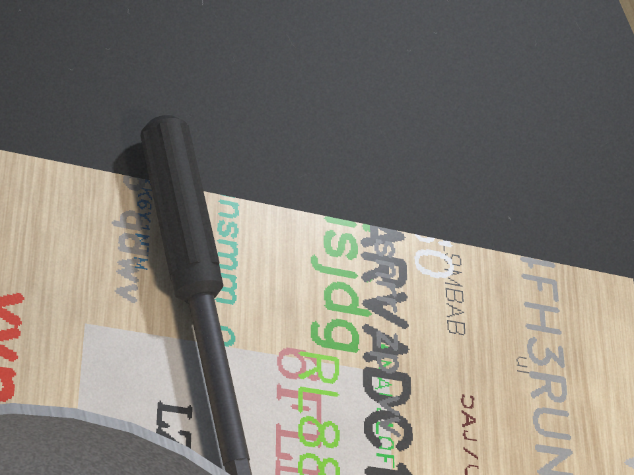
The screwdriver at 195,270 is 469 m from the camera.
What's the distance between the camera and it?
Roughly 469 mm. The 469 m figure must have the wrong number or unit.
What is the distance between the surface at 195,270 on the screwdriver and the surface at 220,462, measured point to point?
67 mm
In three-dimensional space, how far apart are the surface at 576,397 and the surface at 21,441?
244 mm
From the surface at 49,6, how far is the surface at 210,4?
68 mm
